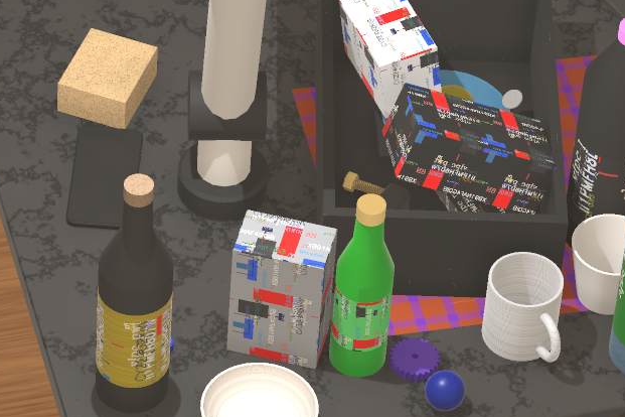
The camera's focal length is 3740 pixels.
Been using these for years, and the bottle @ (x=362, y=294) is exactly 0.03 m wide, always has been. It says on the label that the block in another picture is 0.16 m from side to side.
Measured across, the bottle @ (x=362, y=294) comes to 0.03 m.
